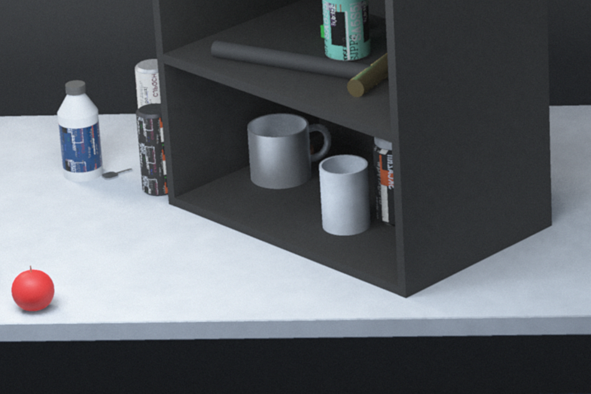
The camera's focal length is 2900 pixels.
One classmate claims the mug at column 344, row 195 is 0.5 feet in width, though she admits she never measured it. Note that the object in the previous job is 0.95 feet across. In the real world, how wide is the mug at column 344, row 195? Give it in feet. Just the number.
0.2
